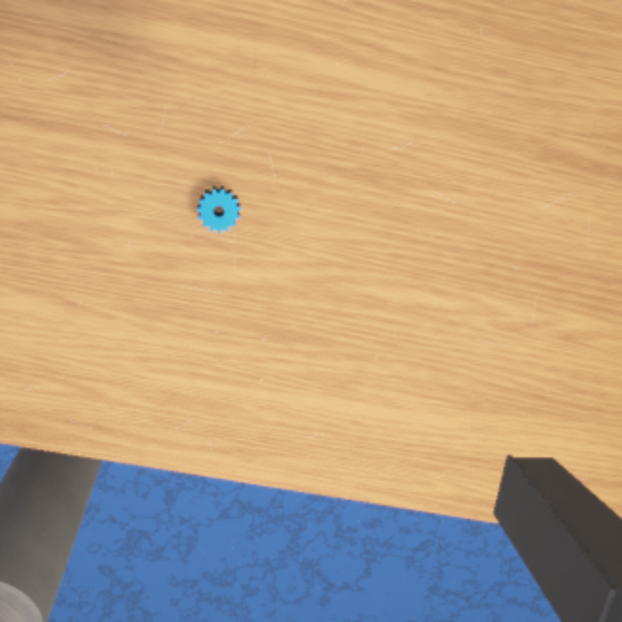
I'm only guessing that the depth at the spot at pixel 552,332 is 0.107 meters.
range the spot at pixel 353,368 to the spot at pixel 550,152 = 0.171 meters
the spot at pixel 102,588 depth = 1.422 meters
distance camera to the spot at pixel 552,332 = 0.401 meters
